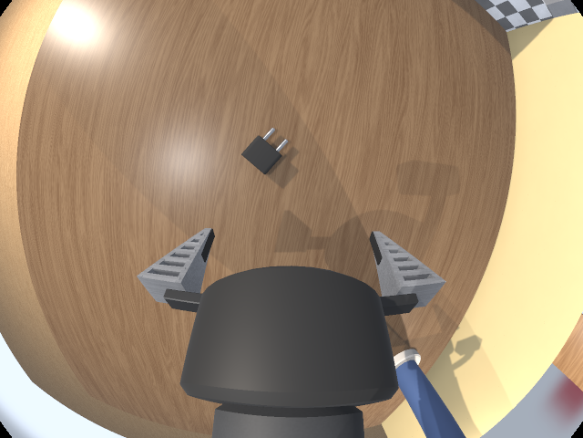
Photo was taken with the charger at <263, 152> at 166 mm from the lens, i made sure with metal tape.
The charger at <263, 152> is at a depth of 166 mm.
